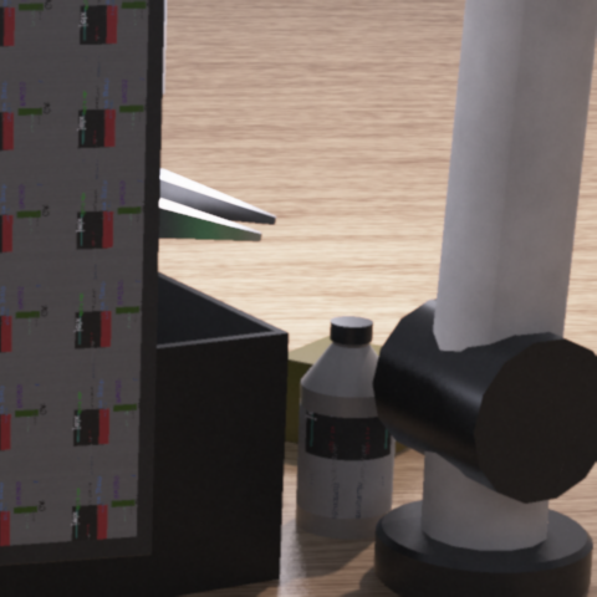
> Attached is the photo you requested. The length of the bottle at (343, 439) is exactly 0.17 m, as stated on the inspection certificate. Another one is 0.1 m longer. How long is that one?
0.27 m.
